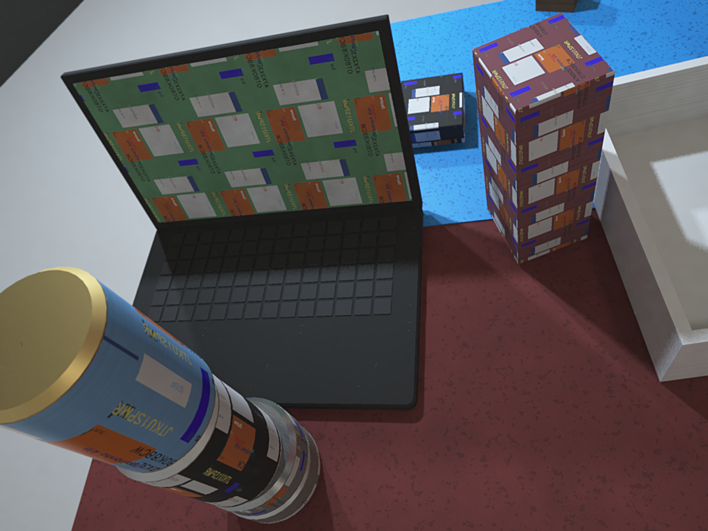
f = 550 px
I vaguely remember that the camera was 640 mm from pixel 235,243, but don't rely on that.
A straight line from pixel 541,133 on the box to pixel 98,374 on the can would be 310 mm long.
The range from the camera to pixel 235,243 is 602 mm.
